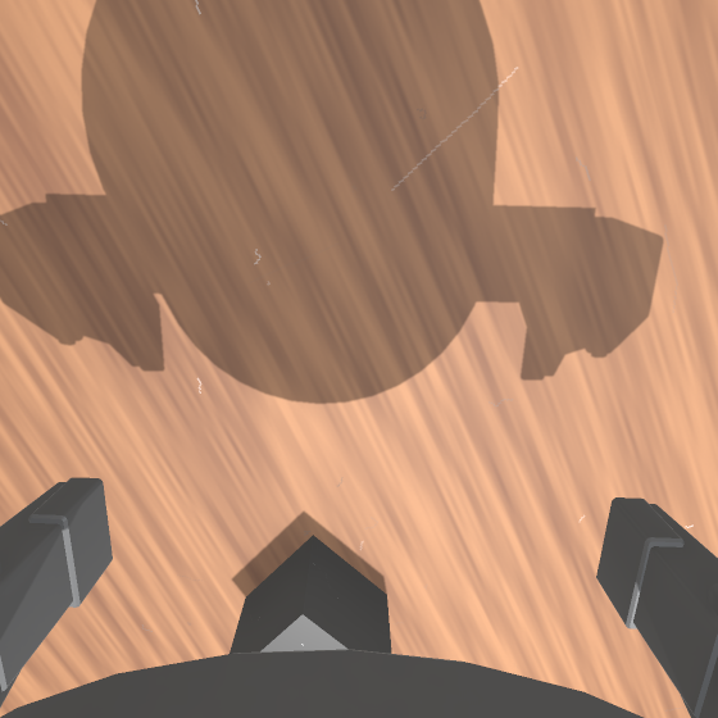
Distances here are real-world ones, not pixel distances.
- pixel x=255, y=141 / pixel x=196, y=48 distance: 3 cm
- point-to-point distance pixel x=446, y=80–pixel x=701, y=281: 10 cm
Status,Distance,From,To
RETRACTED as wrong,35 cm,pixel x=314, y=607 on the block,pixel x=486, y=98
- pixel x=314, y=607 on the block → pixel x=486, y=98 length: 16 cm
